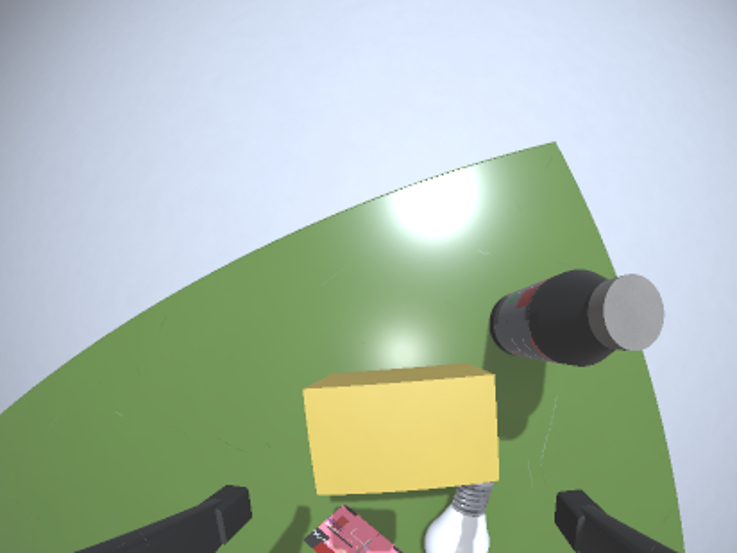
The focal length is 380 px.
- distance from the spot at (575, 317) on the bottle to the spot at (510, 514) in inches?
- 8 in
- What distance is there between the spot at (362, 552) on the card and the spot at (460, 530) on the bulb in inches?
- 3.7 in
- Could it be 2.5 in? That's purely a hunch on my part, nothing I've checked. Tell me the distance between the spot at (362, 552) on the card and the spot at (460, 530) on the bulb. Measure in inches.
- 3.7 in
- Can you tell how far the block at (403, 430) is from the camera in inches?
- 7.2 in
